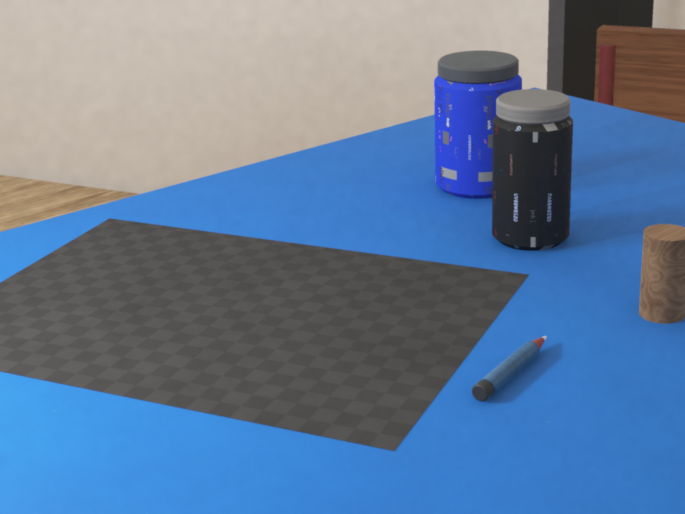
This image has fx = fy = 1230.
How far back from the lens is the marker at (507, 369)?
about 0.843 meters

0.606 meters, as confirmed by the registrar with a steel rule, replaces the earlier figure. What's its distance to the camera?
0.606 meters

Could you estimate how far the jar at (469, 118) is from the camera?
about 0.834 meters

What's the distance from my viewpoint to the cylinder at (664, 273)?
about 0.654 meters

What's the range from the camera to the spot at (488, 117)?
about 0.832 meters

